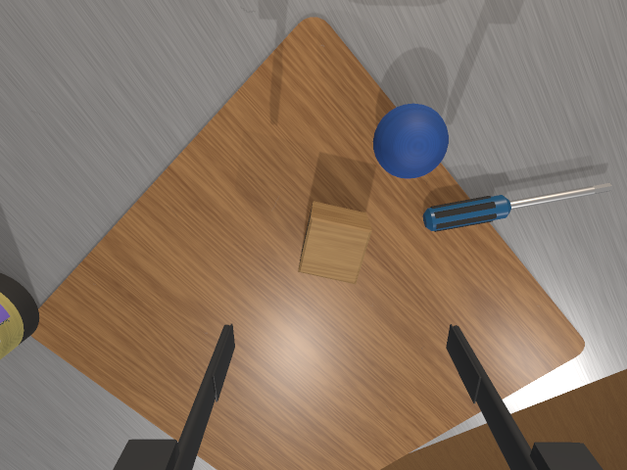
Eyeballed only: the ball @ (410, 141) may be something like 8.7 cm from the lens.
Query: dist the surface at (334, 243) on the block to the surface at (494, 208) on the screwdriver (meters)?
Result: Approximately 0.098m.
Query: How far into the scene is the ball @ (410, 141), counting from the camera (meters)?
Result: Approximately 0.176m.
